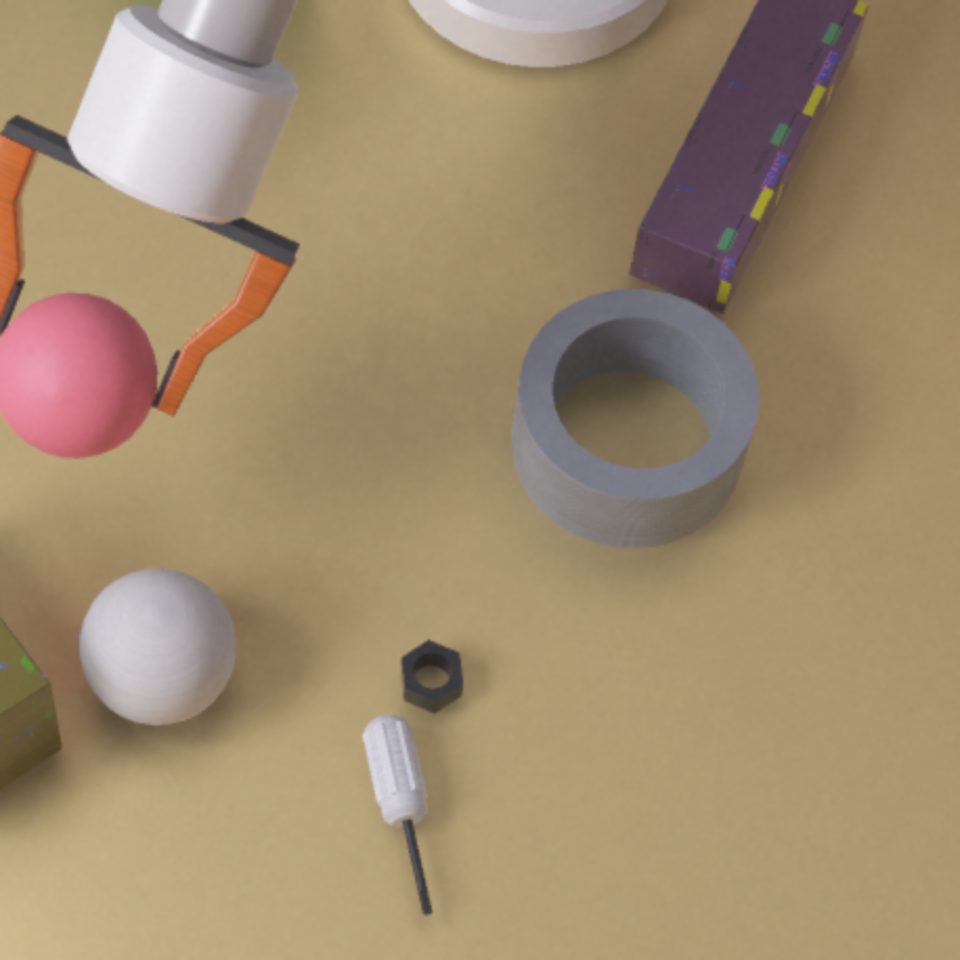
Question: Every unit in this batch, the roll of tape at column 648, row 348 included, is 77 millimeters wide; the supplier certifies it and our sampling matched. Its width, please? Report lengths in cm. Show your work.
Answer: Actual size = 7.7 cm (from the question)
There's nothing to calculate: the width is 7.7 cm.
